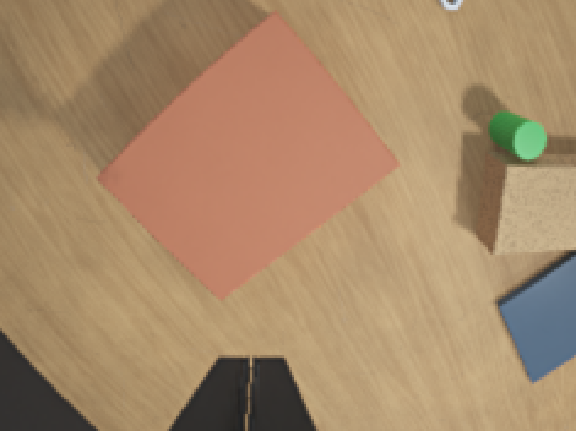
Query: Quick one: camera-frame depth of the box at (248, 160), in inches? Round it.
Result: 6 in.
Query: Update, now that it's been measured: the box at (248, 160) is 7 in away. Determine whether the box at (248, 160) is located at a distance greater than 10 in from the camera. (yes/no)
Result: No.
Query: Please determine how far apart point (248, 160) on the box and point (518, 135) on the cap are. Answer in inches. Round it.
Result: 5 in.
